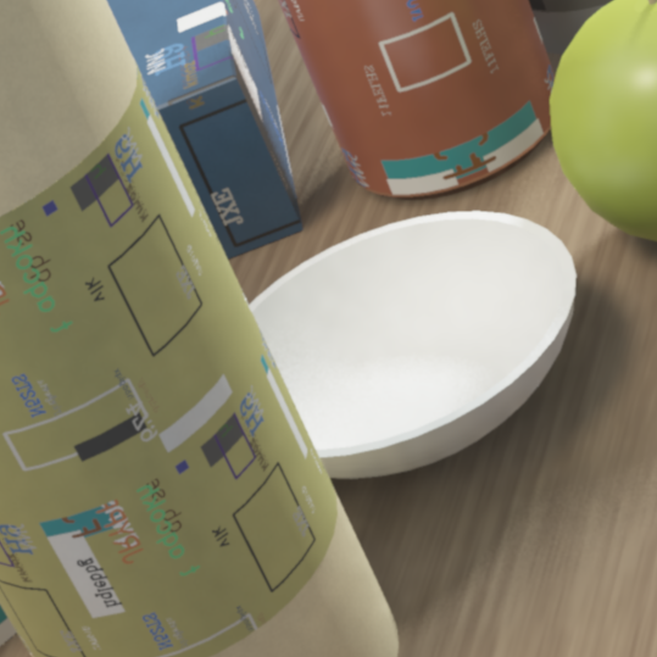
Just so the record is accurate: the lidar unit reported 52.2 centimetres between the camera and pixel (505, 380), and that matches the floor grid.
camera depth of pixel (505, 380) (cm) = 52.2
